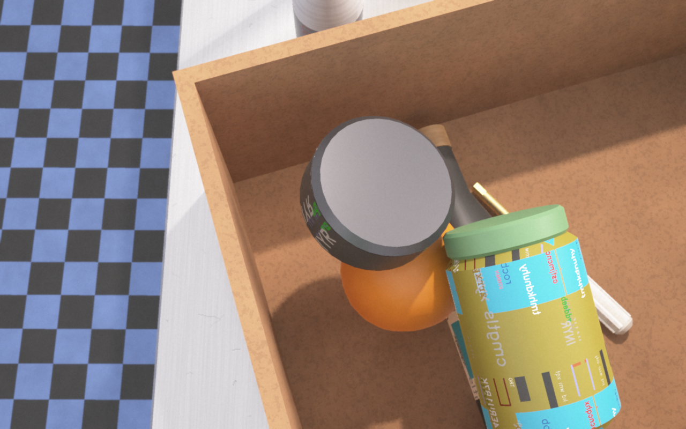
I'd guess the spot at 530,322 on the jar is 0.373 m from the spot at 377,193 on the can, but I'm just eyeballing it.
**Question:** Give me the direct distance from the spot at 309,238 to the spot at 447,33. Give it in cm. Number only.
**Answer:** 19

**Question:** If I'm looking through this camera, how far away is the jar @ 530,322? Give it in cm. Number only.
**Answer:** 41.1

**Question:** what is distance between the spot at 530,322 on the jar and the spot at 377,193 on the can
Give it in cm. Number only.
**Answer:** 10.7

